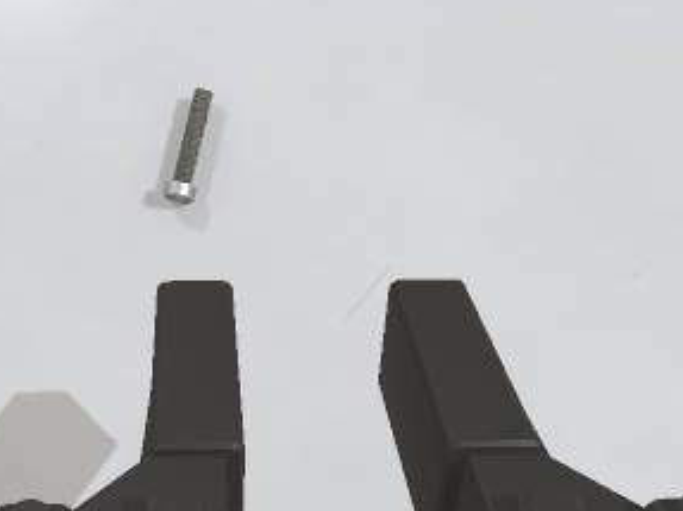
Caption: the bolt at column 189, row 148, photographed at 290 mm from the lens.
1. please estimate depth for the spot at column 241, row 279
288 mm
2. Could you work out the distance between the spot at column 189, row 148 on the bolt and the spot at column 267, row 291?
54 mm
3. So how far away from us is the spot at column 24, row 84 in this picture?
307 mm
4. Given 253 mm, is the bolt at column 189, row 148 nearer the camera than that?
nope
